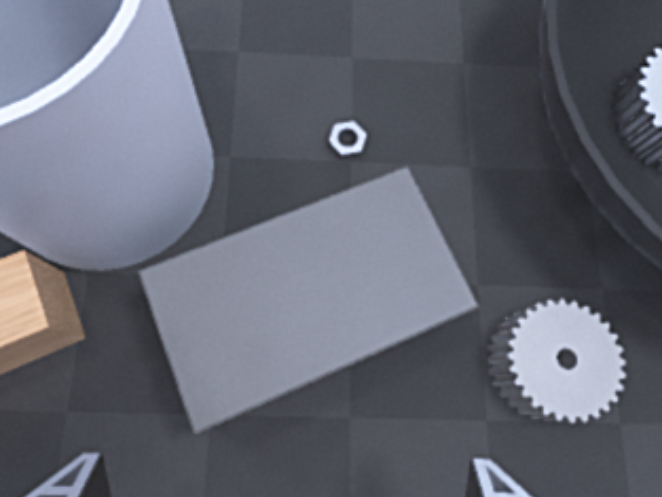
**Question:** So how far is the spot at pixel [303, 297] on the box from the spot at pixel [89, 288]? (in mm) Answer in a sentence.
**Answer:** Measured in 3D, the distance from the spot at pixel [303, 297] on the box to the spot at pixel [89, 288] is 86 millimeters.

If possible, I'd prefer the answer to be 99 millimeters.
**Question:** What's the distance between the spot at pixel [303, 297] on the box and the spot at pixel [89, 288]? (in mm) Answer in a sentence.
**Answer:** The segment joining the spot at pixel [303, 297] on the box and the spot at pixel [89, 288] has a length of 86 millimeters.

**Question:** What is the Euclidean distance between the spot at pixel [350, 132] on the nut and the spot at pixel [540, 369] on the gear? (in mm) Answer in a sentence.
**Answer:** As the crow flies, the spot at pixel [350, 132] on the nut to the spot at pixel [540, 369] on the gear is 110 millimeters.

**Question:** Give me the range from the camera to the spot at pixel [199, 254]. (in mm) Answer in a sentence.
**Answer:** The camera is separated from the spot at pixel [199, 254] by 169 millimeters.

